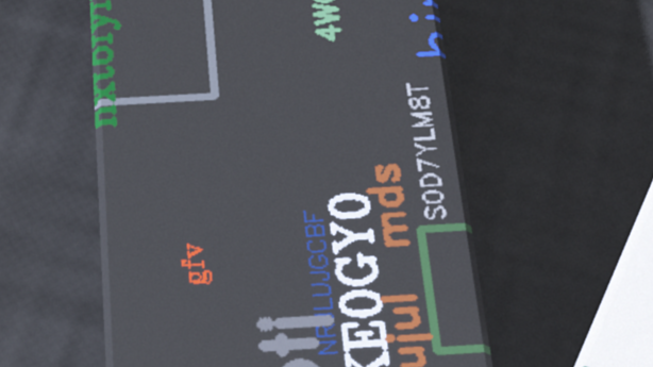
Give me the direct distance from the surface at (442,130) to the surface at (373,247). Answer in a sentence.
Going straight from the surface at (442,130) to the surface at (373,247) covers 18 mm.

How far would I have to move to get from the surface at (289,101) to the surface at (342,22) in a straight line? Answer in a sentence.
Between the surface at (289,101) and the surface at (342,22), the distance is 13 mm.

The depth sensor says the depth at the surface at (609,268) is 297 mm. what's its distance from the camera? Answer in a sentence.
The camera sees the surface at (609,268) at a depth of 297 mm.

